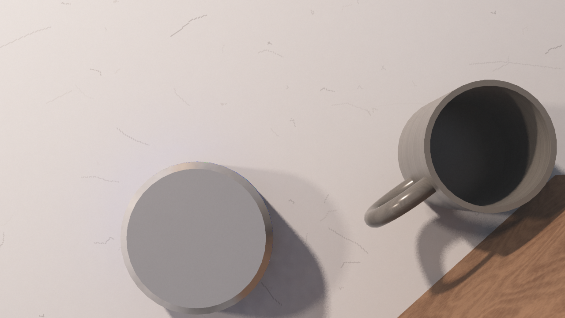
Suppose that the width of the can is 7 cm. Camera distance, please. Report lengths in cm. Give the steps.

True size = 7.0 cm (from the question)
Opposite edges: (142, 292), (251, 183)
Apparent size = √((251 − 142)² + (292 − 183)²) = 154 px
Focal length ≈ 920 px
Distance = focal length × true size ÷ apparent size = 920 × 7.0 ÷ 154 = 41.8 cm
